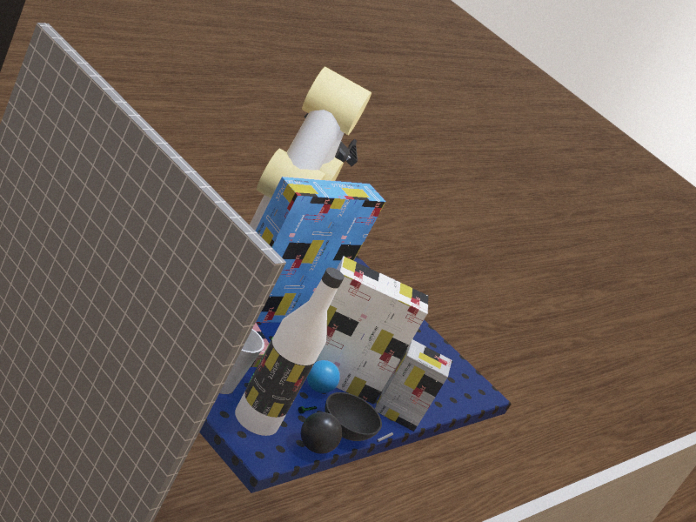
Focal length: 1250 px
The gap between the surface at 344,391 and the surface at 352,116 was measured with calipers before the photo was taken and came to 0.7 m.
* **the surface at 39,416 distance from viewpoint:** 2.6 m.
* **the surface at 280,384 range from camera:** 2.7 m.
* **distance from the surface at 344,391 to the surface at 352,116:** 0.7 m.
